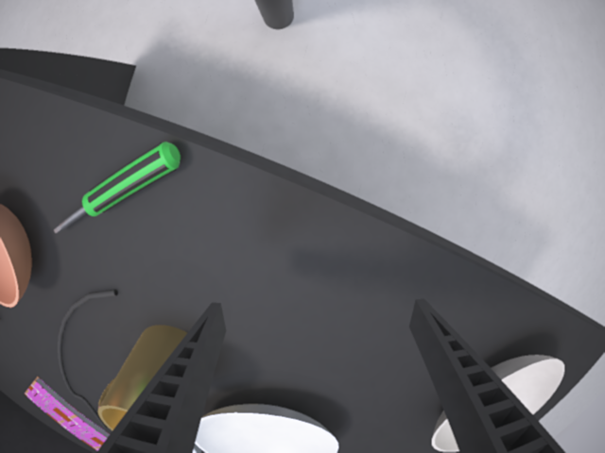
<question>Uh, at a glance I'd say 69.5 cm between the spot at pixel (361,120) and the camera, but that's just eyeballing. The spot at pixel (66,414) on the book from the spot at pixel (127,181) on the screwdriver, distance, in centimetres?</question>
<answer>About 46.5 cm apart.</answer>
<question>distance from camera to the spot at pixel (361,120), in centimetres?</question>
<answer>80.6 cm or so.</answer>
